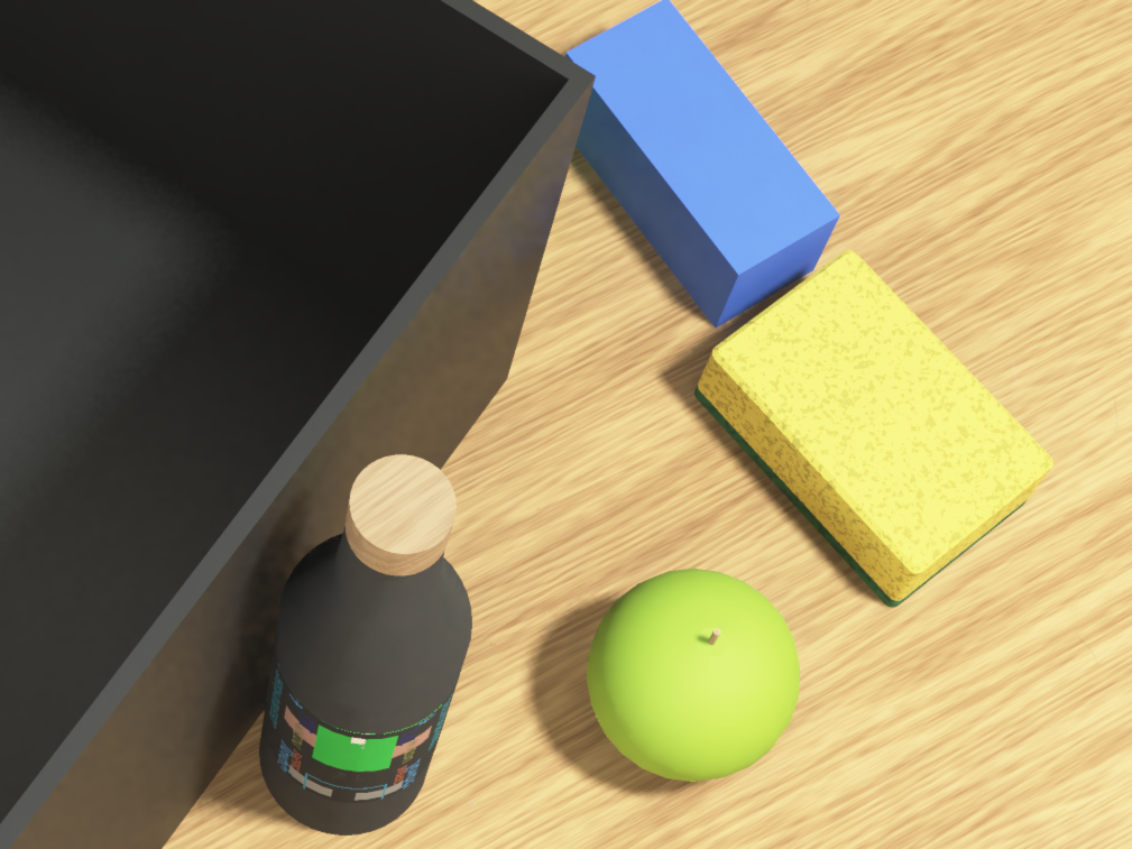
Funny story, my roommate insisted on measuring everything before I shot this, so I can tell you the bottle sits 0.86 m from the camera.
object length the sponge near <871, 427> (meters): 0.114
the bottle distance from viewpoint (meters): 0.86
